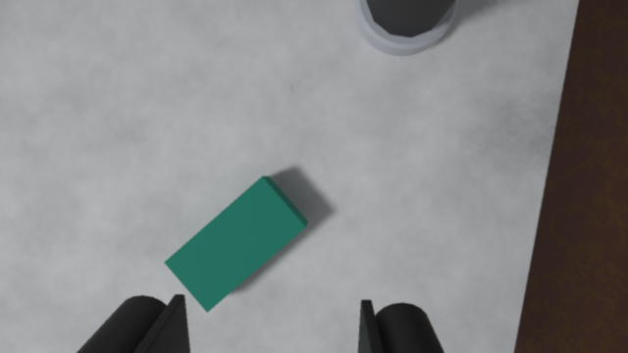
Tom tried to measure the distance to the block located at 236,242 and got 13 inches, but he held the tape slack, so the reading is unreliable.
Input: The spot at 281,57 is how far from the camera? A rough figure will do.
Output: The camera is 12 inches from the spot at 281,57.
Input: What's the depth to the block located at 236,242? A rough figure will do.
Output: Approximately 11 inches.
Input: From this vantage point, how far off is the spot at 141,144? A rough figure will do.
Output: The depth is 12 inches.
